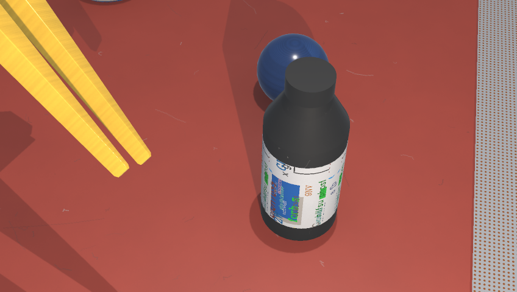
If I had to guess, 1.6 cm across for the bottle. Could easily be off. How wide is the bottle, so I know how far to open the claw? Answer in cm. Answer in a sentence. Edge to edge, the bottle spans 5.2 cm.
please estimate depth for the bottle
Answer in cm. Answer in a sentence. The bottle sits 46.3 cm from the camera.
